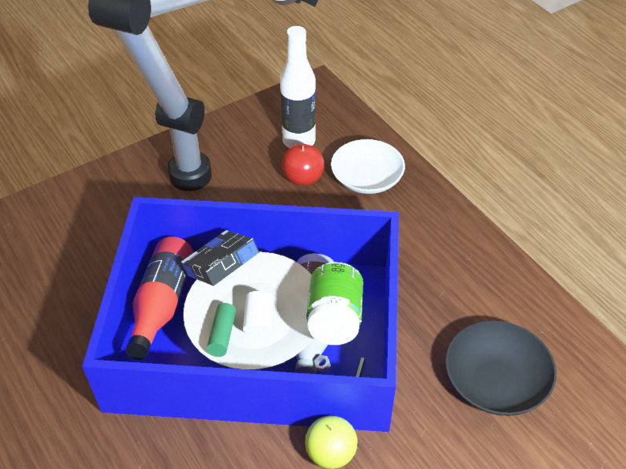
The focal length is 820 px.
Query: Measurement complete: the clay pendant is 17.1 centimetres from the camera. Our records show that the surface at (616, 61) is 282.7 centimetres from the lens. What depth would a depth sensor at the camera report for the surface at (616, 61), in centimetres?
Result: 282.7
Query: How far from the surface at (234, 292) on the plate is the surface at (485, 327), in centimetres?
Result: 36.9
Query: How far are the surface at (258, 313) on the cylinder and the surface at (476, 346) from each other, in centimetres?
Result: 32.5
